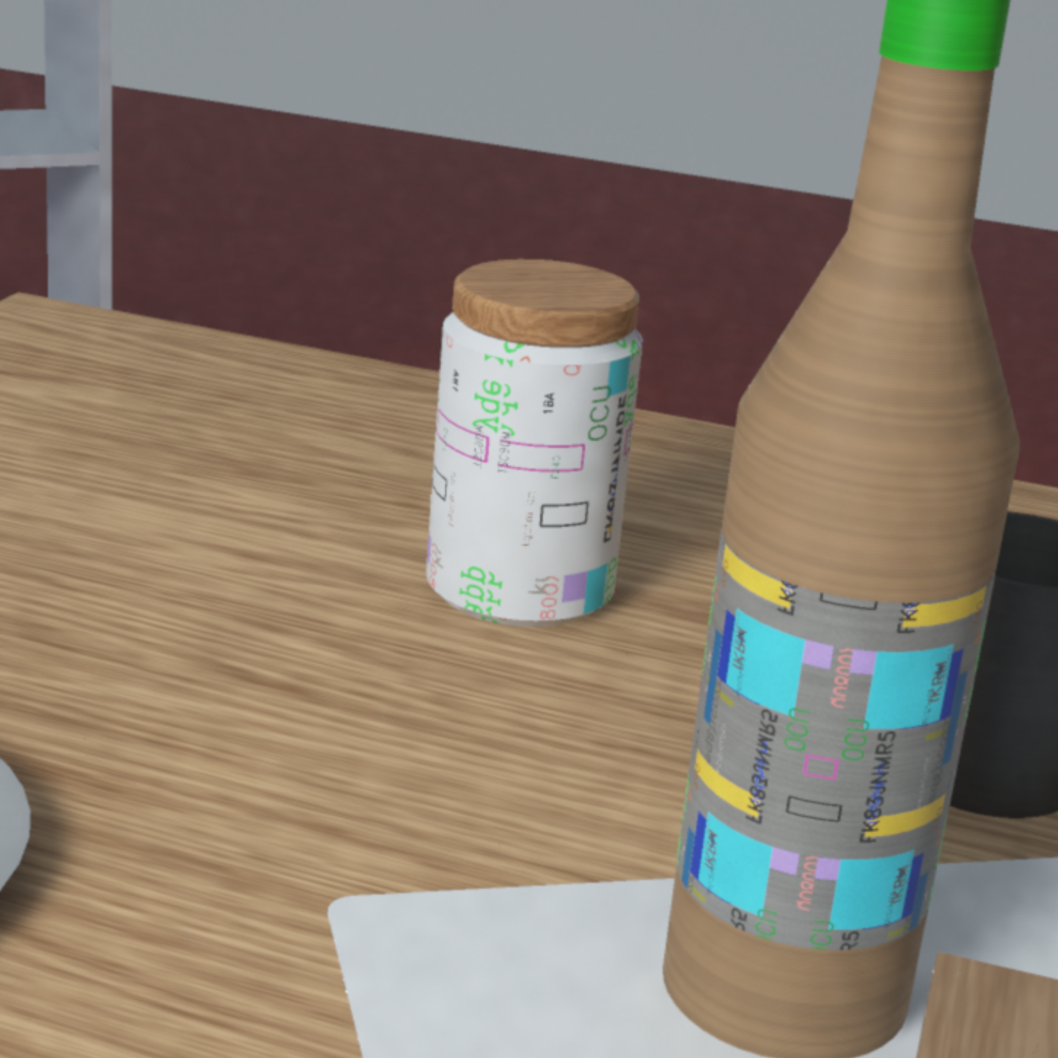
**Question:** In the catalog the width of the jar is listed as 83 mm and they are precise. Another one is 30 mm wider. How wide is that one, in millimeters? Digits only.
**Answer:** 113

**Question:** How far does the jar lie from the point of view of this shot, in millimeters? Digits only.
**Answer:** 858

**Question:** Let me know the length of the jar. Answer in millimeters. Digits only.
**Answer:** 160

